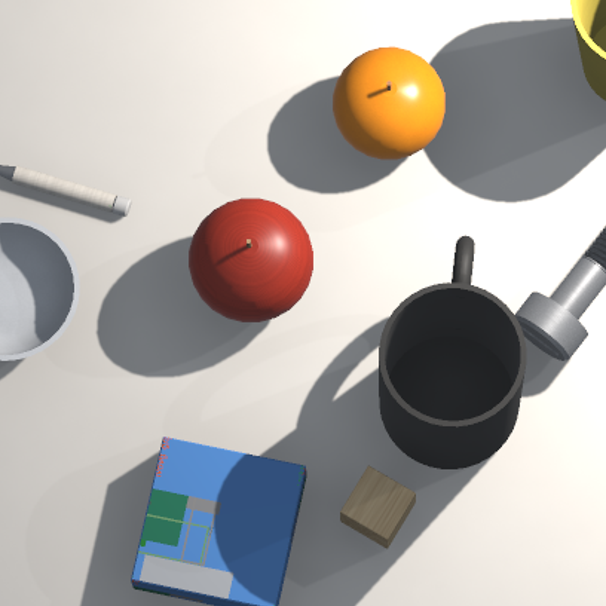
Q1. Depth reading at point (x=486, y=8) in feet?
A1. 7 feet

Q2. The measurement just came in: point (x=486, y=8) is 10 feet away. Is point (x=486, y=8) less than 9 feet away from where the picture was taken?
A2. No

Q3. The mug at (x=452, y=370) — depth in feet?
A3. 10 feet

